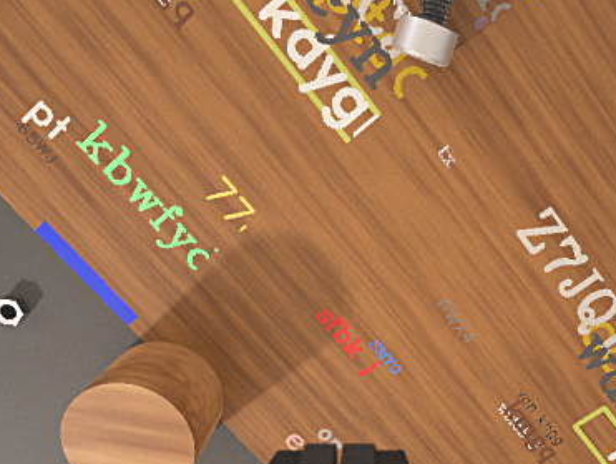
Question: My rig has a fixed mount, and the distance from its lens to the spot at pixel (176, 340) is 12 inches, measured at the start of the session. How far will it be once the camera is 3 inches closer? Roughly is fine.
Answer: 9 inches.

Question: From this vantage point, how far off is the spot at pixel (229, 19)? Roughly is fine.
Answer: About 10 inches.

